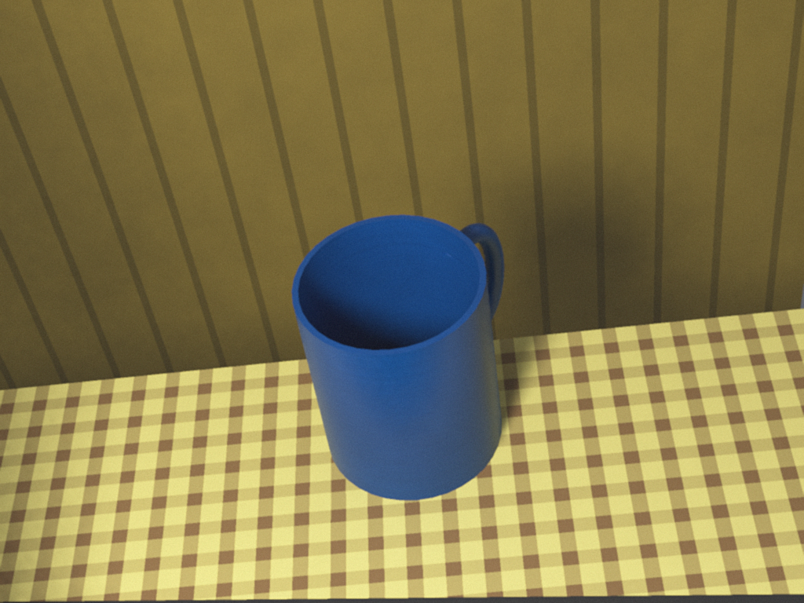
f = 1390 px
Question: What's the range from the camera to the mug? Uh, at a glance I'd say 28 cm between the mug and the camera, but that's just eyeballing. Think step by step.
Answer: Physical size ~ 14.2 cm
Edge pixels: (394, 499), (399, 215)
Apparent size = sqrt((399 - 394)**2 + (499 - 215)**2) = 284 px
Depth = focal length * physical size / apparent size = 1390 * 14.2 / 284 = 69.5 cm
